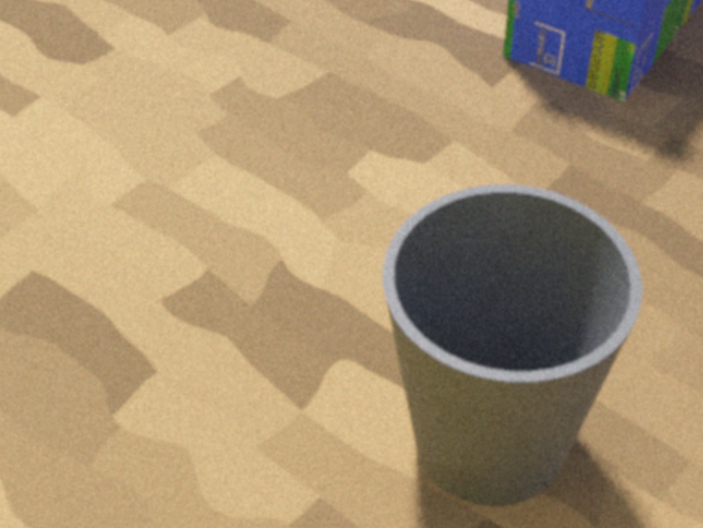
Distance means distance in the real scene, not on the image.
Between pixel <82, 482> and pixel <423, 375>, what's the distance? 0.127 m
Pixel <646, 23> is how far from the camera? 0.449 m
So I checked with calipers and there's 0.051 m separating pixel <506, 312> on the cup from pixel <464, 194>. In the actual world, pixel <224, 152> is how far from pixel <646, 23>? 0.18 m
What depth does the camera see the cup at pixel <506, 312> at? 0.358 m
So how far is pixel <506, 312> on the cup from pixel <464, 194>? 0.051 m
